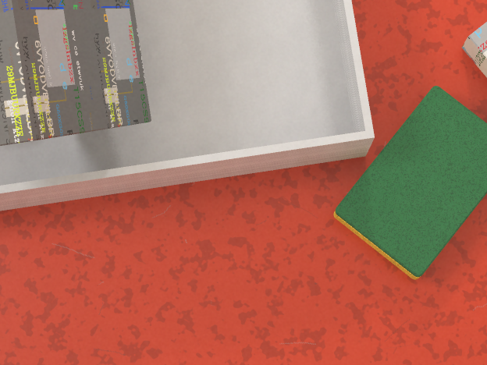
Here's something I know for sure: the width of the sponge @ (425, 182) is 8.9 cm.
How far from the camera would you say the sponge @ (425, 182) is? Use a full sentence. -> The sponge @ (425, 182) is at a depth of 144.2 cm.
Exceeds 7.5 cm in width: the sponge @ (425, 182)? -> yes
